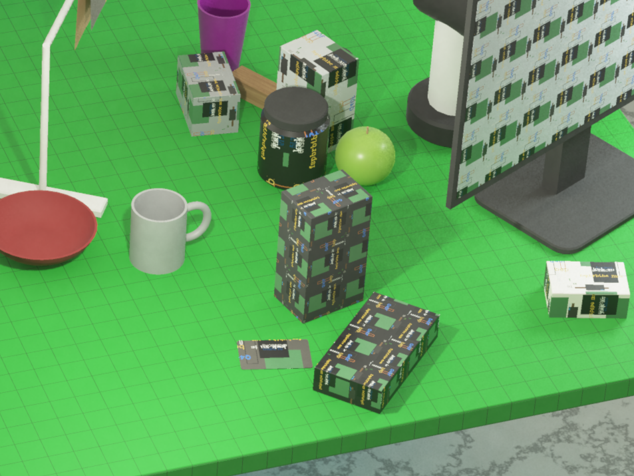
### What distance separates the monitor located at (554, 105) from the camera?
About 461 centimeters

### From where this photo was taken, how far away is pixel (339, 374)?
About 439 centimeters

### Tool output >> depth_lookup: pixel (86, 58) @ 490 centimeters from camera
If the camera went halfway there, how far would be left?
245 centimeters

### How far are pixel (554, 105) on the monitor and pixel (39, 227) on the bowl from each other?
About 65 centimeters

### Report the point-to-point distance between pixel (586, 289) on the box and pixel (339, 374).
About 35 centimeters

